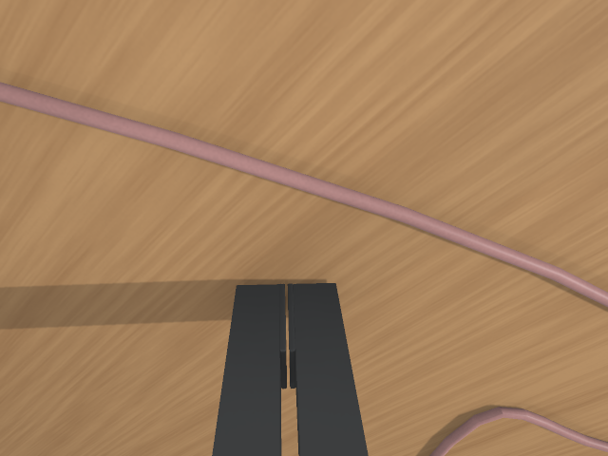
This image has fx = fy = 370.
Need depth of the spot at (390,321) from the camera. 4.4 inches
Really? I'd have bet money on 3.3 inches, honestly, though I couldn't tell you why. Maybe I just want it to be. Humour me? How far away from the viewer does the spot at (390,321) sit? 4.4 inches
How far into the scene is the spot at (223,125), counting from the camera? 3 inches
